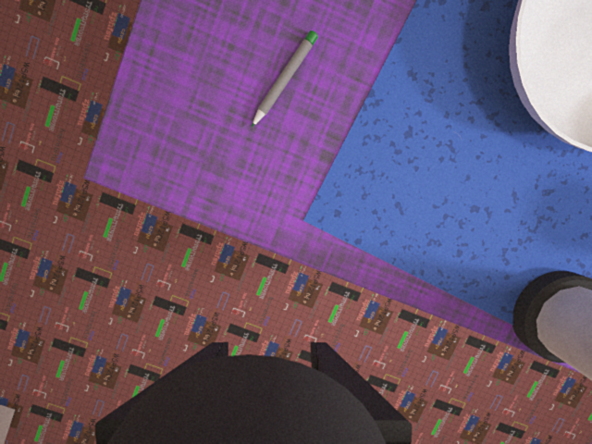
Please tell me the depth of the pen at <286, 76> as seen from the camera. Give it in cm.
The pen at <286, 76> sits about 28.8 cm away.
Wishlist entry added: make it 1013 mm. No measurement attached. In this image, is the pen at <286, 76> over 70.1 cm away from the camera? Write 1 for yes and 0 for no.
0
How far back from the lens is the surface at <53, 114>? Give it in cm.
96.2 cm or so.
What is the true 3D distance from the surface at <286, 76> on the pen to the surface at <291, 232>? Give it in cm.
About 14 cm.
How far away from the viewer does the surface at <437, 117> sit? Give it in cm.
Somewhere near 30.4 cm.
